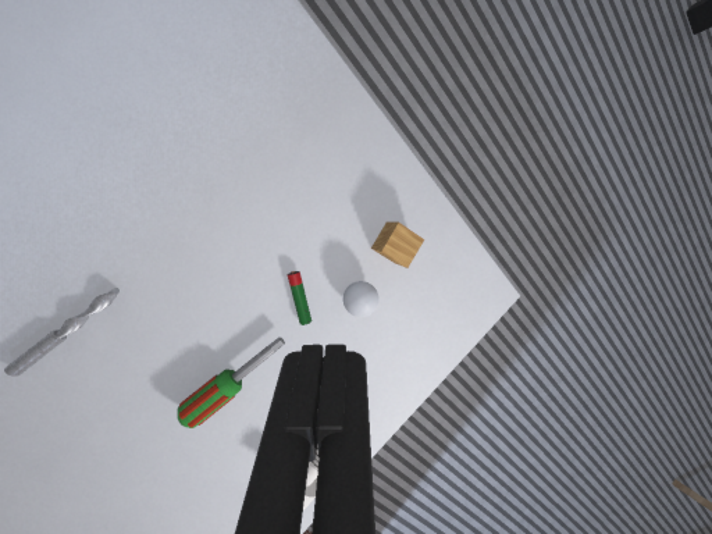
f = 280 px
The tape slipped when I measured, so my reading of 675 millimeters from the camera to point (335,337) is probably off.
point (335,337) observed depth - 253 millimeters.
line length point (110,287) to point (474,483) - 1650 millimeters.
